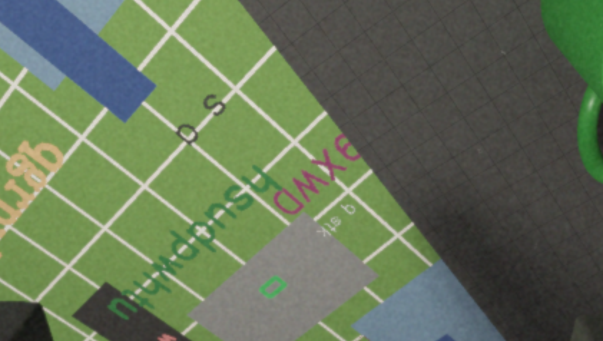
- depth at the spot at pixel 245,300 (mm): 431
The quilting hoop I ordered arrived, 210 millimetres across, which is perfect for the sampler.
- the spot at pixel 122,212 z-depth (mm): 410
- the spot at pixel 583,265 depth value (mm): 387
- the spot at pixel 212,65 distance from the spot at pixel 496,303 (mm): 238
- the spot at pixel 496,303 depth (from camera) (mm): 408
